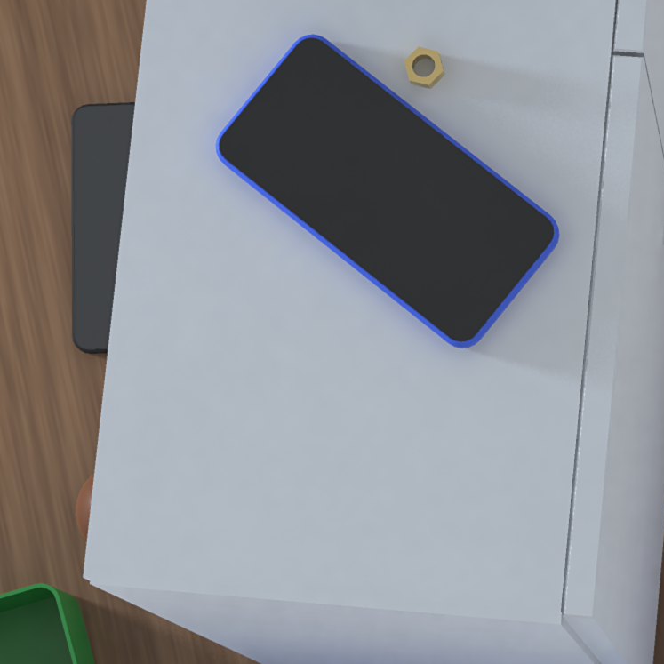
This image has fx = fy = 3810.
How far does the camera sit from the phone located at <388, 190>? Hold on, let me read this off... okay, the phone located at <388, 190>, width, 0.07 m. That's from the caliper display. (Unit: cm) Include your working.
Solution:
Physical size = 7.0 cm (as stated)
Opposite edges: (337, 253), (437, 127)
Size in pixels = √((437 − 337)² + (253 − 127)²) = 161 px
Distance = focal length × physical size / size in pixels = 3810 × 7.0 / 161 = 165.7 cm
